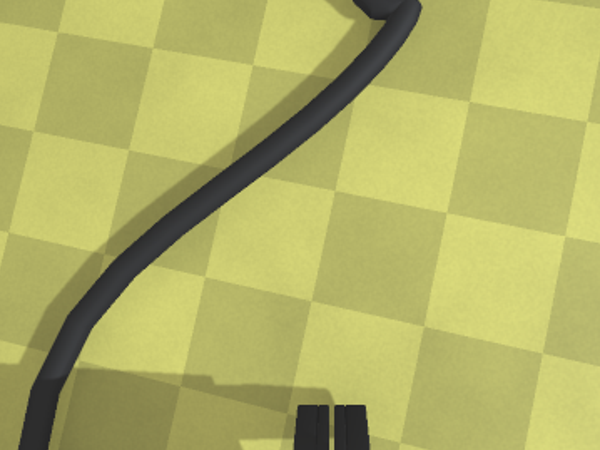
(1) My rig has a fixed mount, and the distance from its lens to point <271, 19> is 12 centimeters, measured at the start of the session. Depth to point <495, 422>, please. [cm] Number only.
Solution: 10.5
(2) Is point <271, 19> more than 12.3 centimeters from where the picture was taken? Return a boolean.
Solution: False
